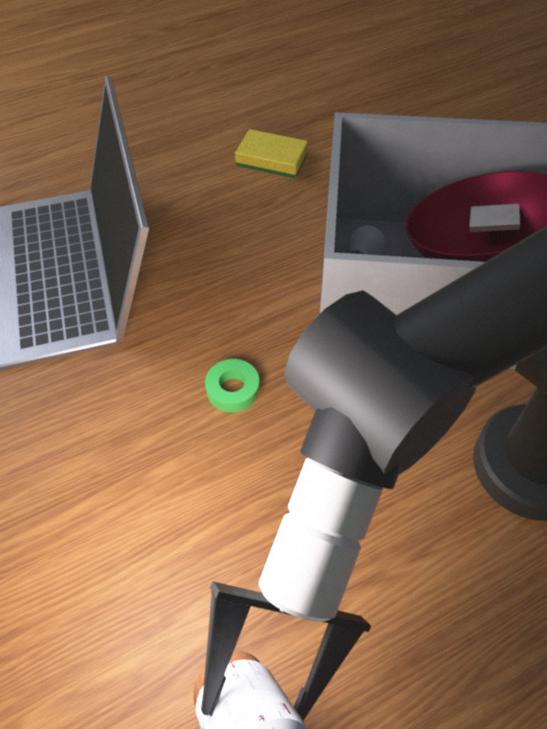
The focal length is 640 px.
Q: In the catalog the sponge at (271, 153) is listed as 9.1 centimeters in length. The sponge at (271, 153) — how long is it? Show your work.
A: Real span ≈ 9.1 cm (given)
Answer: 9.1 cm
